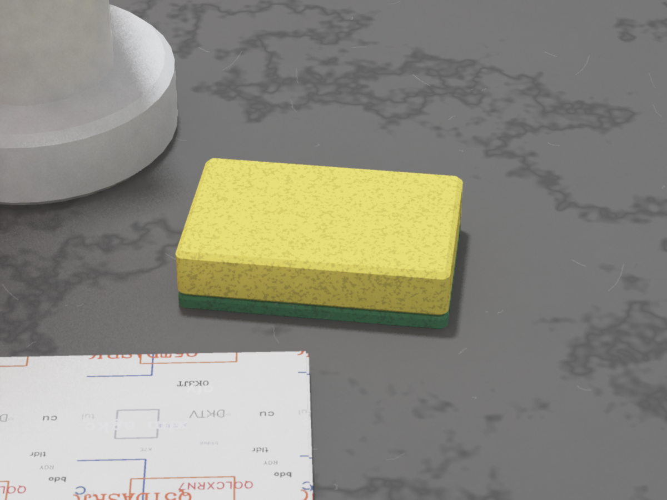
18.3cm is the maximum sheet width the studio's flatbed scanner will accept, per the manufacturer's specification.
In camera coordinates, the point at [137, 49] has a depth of 82.1cm.
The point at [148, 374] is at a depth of 68.5cm.
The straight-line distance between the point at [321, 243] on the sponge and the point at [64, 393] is 11.5cm.
